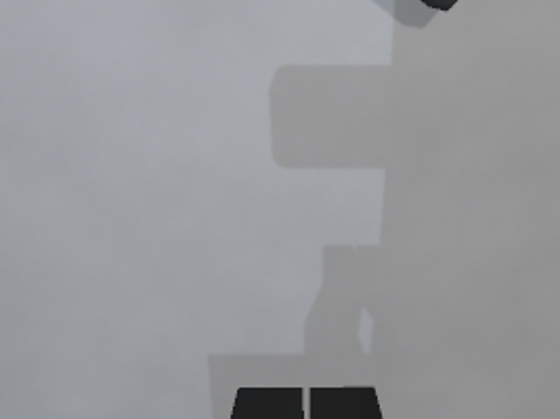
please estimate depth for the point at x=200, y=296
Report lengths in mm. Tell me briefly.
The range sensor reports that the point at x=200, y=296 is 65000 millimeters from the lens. 65000 millimeters can't be right. It looks like about 310 millimeters.
